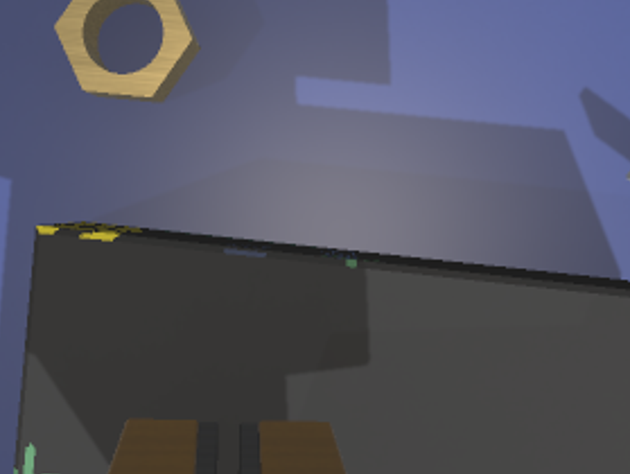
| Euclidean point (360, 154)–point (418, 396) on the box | 0.04m |
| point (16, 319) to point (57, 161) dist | 0.02m |
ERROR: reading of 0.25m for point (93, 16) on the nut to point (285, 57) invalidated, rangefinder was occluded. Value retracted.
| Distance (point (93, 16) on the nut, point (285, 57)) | 0.03m |
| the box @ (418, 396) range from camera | 0.12m |
